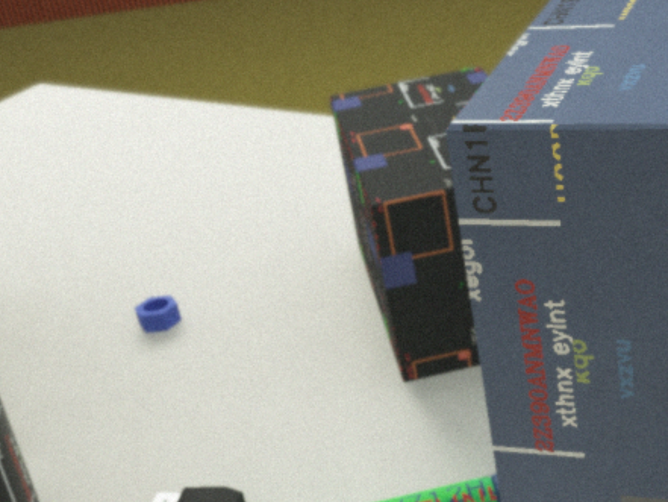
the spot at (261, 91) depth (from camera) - 2.859 metres
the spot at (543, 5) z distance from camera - 3.097 metres
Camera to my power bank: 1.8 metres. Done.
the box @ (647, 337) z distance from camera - 0.249 metres
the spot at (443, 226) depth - 0.432 metres
